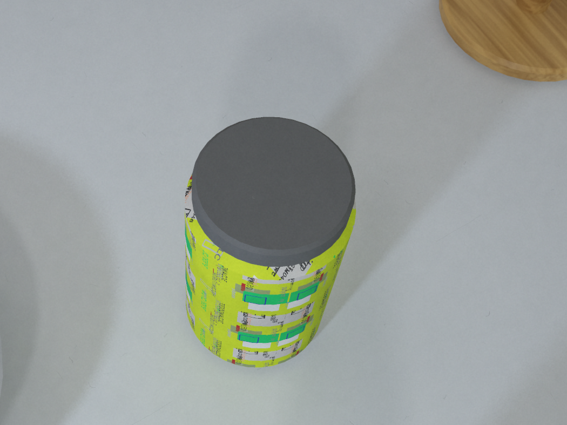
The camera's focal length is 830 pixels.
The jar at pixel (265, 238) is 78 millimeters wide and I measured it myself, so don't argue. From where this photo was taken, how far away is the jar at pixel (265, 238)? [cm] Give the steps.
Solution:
Real size ≈ 7.8 cm (given)
Edge pixels: (185, 242), (348, 242)
Size in pixels = 348 - 185 = 163 px
Distance from the camera = focal length · real size / size in pixels = 830 · 7.8 / 163 = 39.7 cm
